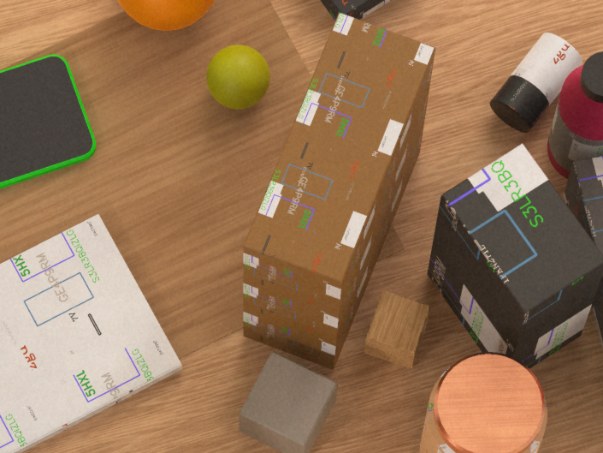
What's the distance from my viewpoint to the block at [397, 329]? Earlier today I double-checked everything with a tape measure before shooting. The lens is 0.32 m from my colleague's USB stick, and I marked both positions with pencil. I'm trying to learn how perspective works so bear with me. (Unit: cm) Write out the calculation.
Physical span ≈ 3.4 cm
Edges: (372, 321), (422, 337)
Apparent span = √((422 − 372)² + (337 − 321)²) = 52 px
Focal length ≈ 3290 px
Depth = focal length × physical span ÷ apparent span = 3290 × 3.4 ÷ 52 = 215.1 cm
